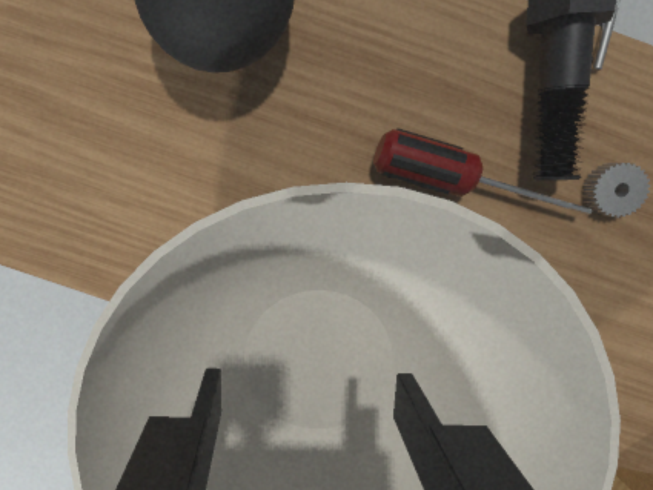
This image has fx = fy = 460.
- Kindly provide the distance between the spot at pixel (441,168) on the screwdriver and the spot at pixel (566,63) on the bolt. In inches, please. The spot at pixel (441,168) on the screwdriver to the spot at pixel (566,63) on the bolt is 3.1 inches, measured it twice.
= 3.1
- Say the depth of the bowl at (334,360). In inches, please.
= 11.8
